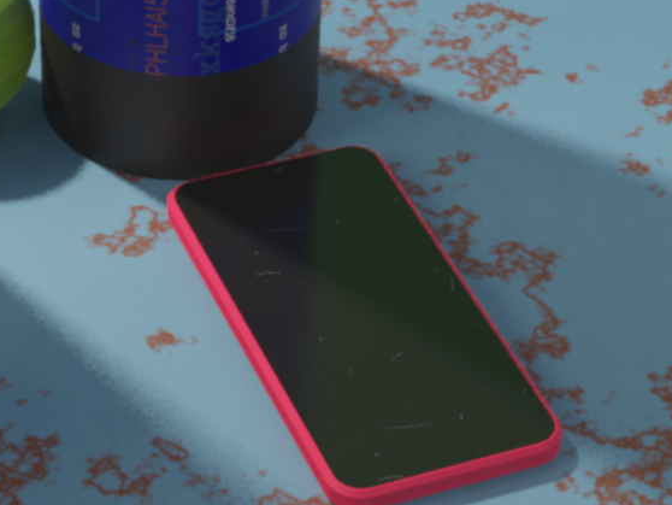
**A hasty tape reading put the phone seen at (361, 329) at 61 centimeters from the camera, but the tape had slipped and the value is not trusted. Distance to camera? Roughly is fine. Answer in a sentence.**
Relative to the camera, the phone seen at (361, 329) sits at a depth of 84 centimeters.

